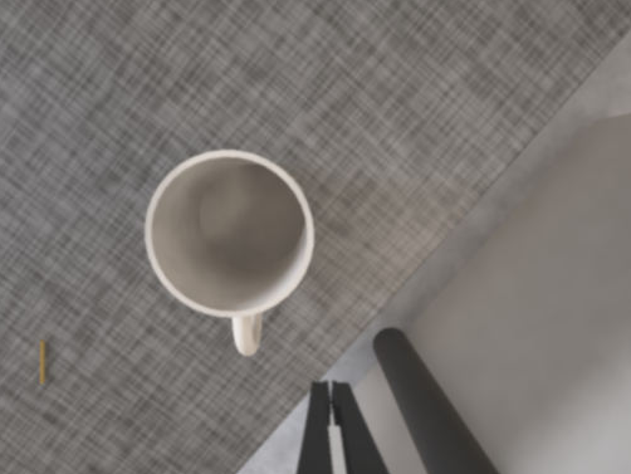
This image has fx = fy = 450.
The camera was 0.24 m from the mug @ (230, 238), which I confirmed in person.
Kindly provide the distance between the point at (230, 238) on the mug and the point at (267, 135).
0.06 m
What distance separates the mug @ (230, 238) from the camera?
0.24 m
